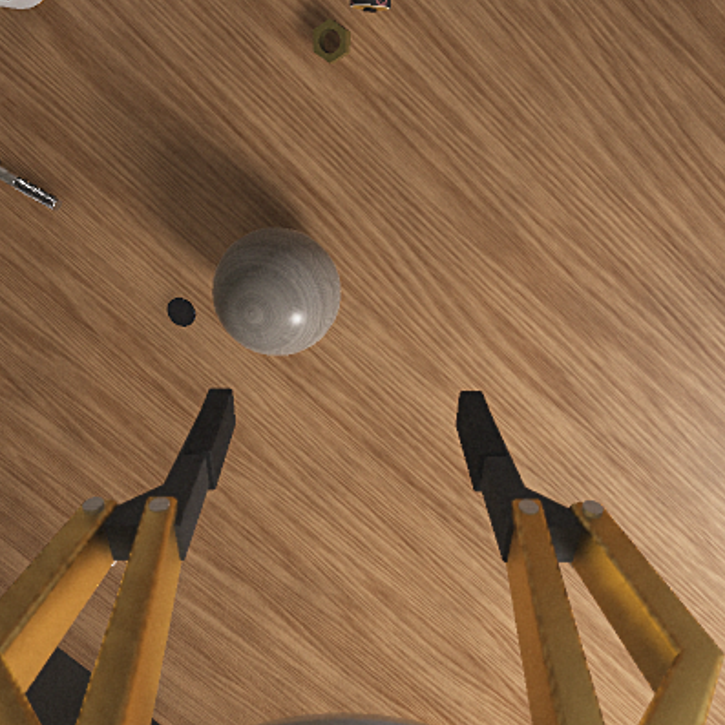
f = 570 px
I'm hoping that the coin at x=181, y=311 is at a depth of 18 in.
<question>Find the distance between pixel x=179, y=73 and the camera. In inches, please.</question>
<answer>11.6</answer>
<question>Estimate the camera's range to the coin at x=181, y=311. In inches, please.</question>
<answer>14</answer>
